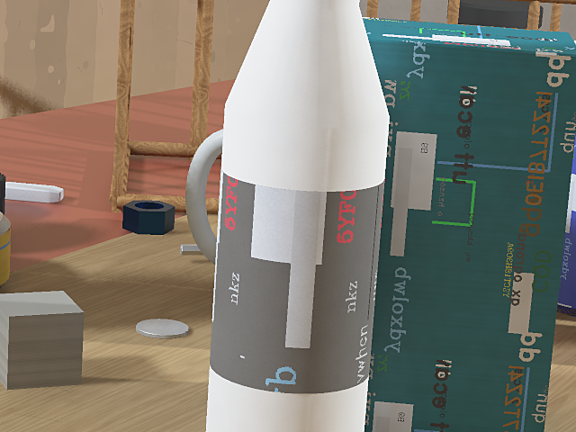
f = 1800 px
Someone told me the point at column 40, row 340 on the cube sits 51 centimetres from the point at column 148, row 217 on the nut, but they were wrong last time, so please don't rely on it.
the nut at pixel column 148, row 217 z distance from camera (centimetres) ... 100.9
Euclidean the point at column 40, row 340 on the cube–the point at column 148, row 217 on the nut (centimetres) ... 26.5
